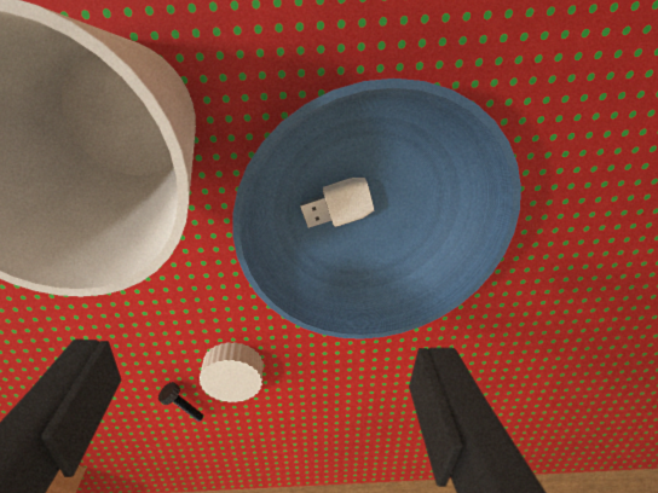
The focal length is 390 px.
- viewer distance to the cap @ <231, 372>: 0.226 m
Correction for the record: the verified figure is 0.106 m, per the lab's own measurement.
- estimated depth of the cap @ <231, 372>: 0.106 m
